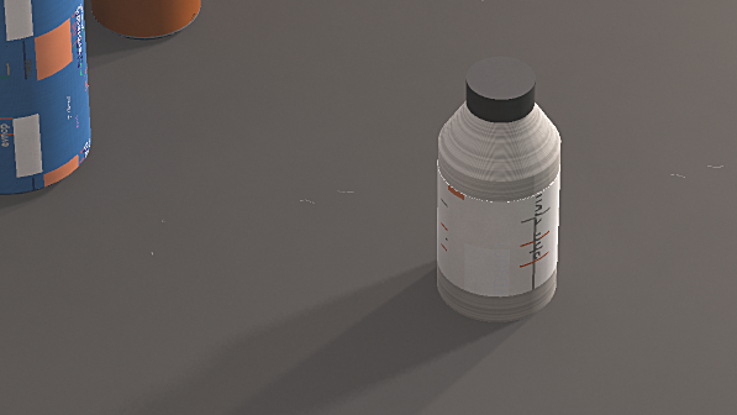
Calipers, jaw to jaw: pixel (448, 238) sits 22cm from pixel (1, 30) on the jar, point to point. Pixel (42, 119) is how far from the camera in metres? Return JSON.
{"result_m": 1.92}
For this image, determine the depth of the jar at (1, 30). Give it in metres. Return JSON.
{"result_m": 1.88}
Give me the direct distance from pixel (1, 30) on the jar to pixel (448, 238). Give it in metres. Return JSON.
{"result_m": 0.22}
